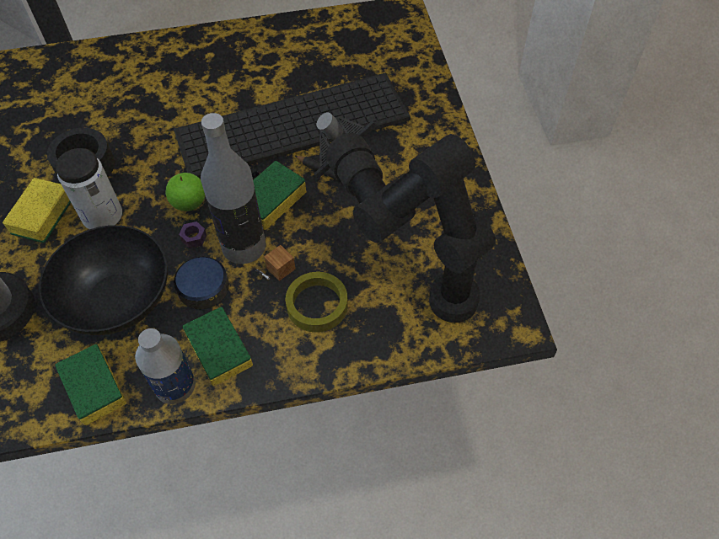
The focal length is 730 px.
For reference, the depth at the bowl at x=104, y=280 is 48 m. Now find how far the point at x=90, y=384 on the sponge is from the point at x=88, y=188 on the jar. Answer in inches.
12.5 in
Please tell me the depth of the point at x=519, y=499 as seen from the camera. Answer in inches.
65.6 in
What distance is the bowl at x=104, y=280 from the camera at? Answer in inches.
It looks closer to 48 in, so I'd double-check that 48 m.
